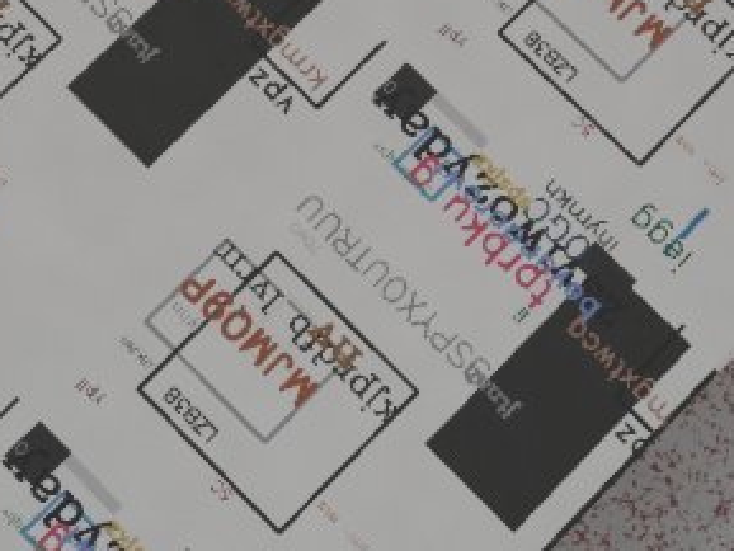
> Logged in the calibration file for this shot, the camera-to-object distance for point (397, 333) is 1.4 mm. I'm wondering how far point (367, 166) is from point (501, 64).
23 mm.
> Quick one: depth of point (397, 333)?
It looks closer to 205 mm, so I'd double-check that 1.4 mm.
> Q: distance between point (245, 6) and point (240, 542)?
72 mm.
